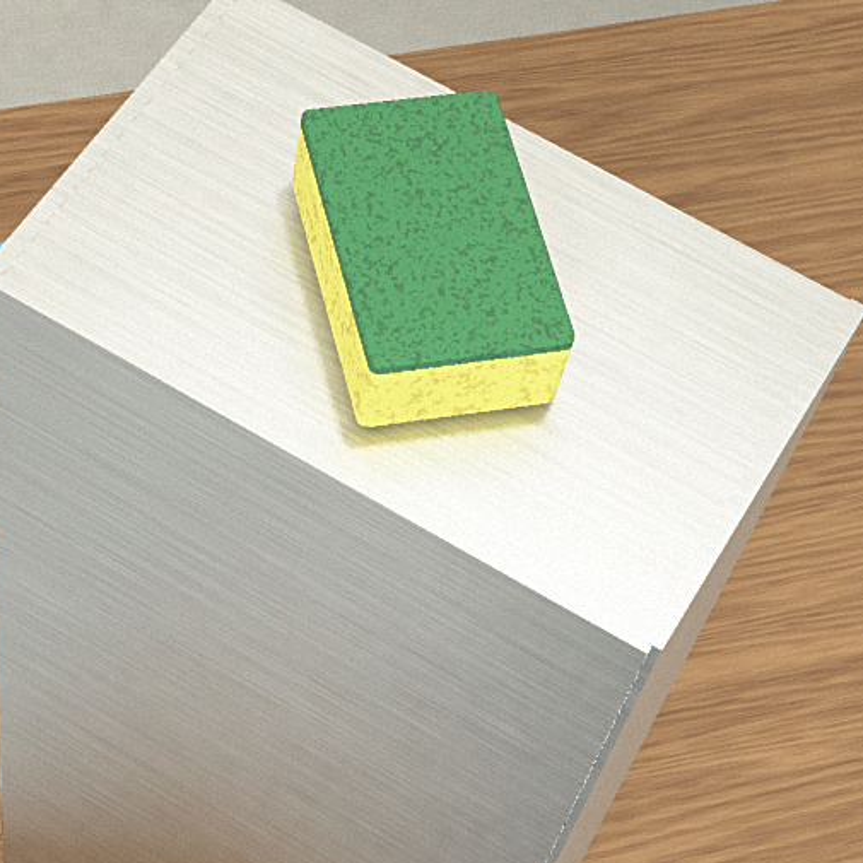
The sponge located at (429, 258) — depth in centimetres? 78.5
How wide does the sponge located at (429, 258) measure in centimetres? 7.6
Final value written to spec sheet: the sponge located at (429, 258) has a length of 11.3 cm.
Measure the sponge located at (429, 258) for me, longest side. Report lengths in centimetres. 11.3
